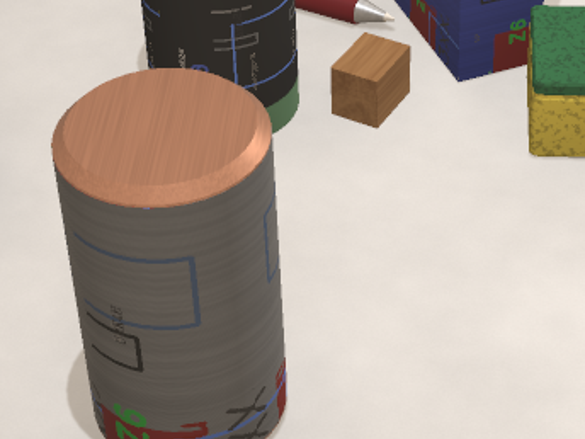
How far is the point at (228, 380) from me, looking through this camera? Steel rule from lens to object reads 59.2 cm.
59.2 cm
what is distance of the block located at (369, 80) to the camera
75.9 cm
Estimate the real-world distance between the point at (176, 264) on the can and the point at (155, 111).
5.4 cm
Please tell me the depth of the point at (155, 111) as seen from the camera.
56.4 cm
